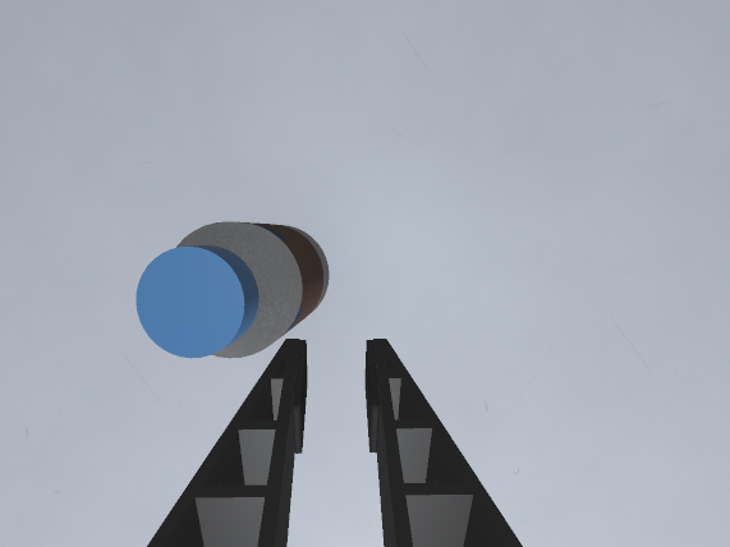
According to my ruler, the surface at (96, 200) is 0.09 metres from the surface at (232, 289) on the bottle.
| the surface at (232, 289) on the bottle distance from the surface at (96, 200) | 0.09 metres |
